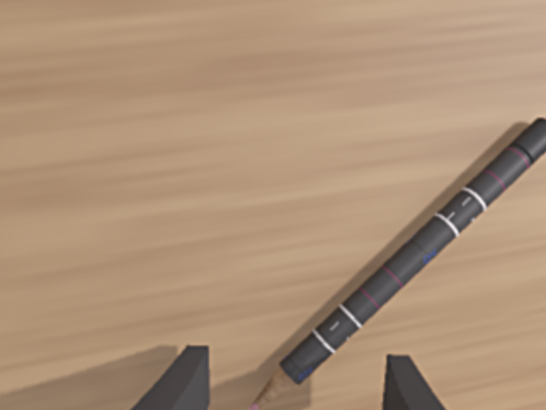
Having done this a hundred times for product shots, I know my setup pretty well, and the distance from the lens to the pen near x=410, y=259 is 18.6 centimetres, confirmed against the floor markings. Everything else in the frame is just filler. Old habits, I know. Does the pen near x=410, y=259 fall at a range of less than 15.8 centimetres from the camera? No.
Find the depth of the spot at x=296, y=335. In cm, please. 19.5
